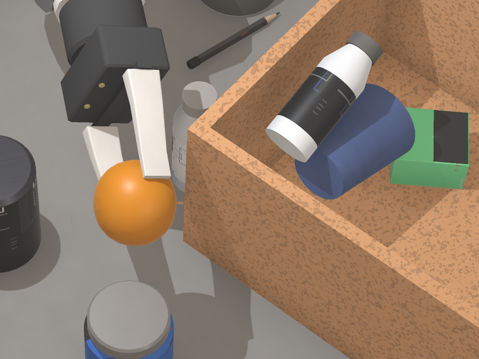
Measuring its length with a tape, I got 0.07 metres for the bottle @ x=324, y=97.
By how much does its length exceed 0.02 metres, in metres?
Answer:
0.05
